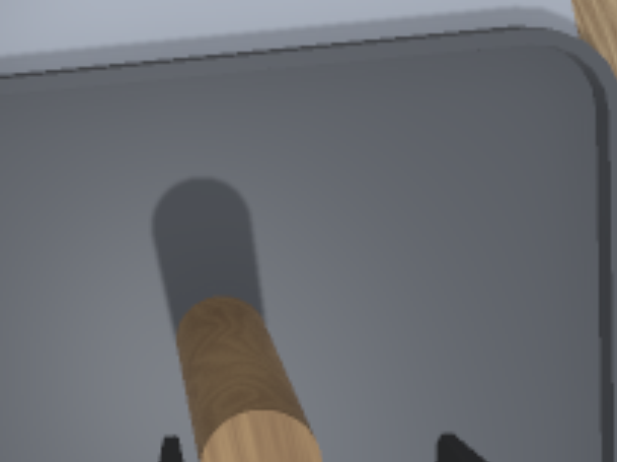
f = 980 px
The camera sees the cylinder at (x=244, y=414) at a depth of 26.9 centimeters.
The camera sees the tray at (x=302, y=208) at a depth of 34.7 centimeters.
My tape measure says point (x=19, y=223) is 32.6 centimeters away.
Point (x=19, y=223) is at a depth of 32.6 centimeters.
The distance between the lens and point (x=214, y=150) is 33.3 centimeters.
